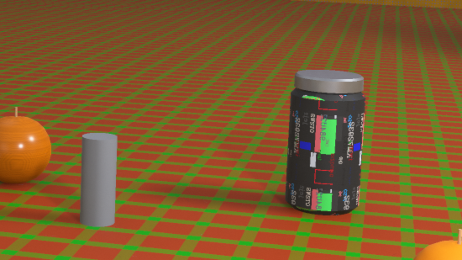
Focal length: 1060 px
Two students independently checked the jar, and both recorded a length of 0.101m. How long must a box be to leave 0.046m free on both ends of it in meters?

0.193m

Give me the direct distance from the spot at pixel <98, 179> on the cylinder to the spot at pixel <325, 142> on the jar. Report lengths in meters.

0.161m

